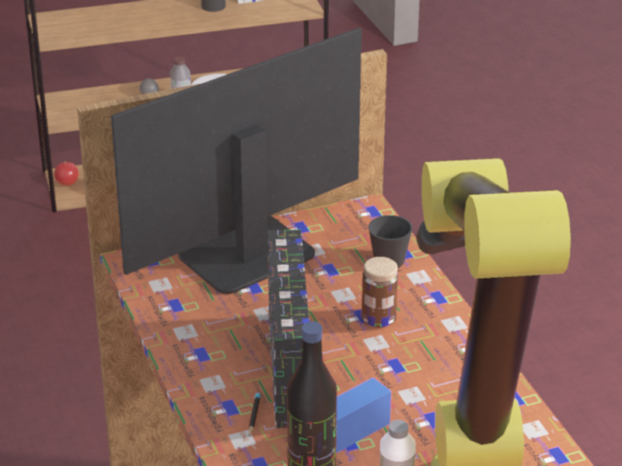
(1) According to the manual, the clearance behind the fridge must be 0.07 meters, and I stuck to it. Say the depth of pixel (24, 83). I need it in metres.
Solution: I'd say 5.29 meters.
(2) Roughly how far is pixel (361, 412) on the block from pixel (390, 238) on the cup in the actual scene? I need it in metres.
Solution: roughly 0.53 meters
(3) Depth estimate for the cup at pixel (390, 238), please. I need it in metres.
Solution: 3.04 meters from the camera.
